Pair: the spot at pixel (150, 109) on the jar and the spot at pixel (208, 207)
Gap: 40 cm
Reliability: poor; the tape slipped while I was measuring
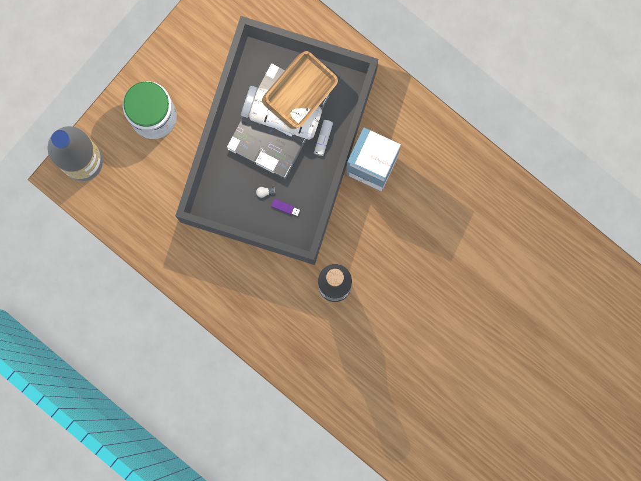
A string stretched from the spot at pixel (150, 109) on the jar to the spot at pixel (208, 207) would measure 24 cm.
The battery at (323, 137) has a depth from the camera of 361 cm.
